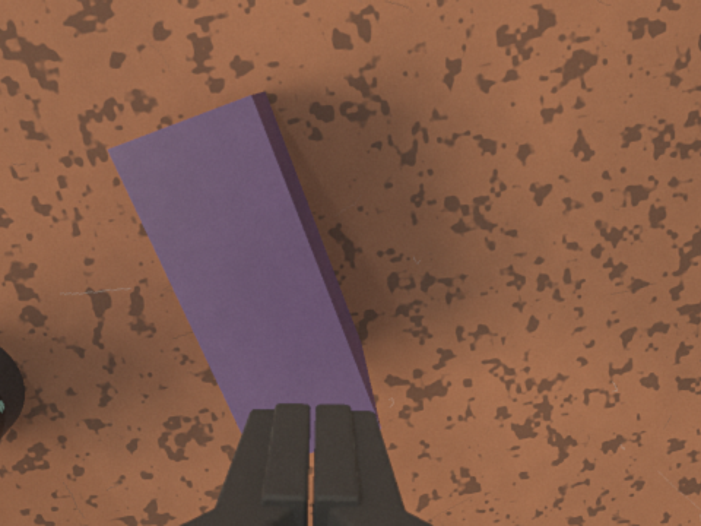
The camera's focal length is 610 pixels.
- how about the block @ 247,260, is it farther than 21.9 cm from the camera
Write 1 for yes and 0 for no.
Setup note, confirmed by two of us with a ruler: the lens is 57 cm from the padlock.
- 0
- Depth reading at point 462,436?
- 22.6 cm
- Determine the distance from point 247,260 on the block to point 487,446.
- 13.2 cm
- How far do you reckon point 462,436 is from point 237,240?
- 12.8 cm
